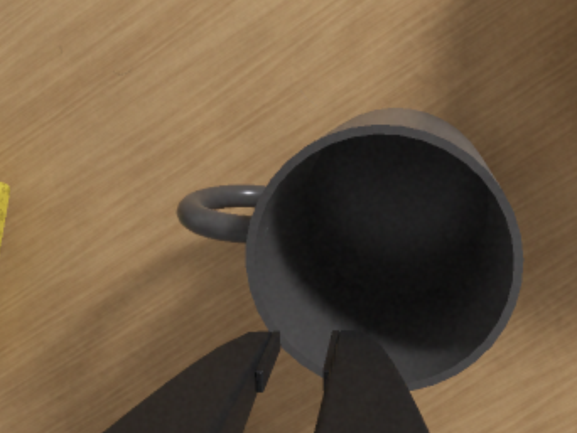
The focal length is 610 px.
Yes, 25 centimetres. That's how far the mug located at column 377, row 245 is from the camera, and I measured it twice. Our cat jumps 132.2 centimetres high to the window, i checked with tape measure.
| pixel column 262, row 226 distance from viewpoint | 18.5 centimetres. |
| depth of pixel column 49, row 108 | 27.1 centimetres. |
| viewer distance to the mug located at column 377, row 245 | 25 centimetres. |
